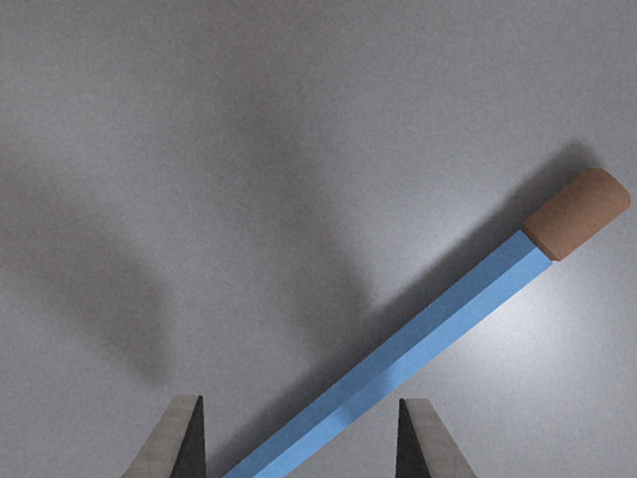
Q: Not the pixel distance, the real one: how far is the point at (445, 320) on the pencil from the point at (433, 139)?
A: 0.029 m.
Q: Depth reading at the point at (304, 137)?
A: 0.086 m.
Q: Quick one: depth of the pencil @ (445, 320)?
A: 0.091 m.
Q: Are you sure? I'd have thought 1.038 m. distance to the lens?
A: 0.091 m.
